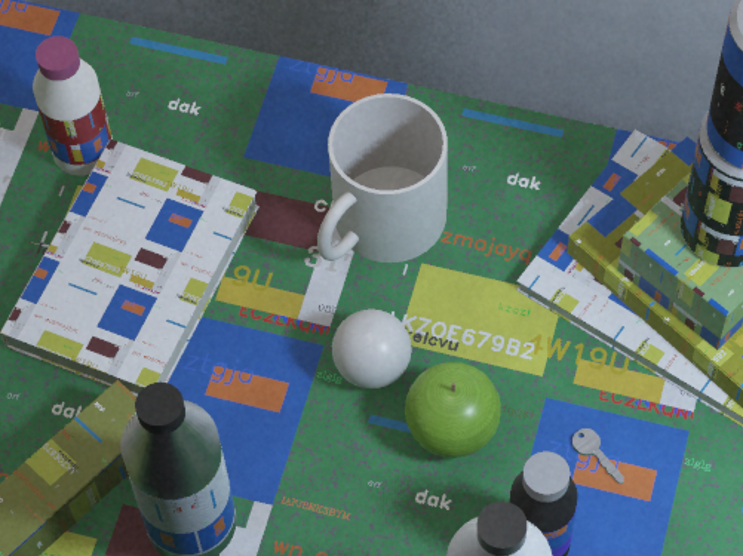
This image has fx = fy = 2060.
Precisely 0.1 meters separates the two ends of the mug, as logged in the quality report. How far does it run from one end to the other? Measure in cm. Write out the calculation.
Real size ≈ 10.0 cm (as stated)
So the length is 10.0 cm.
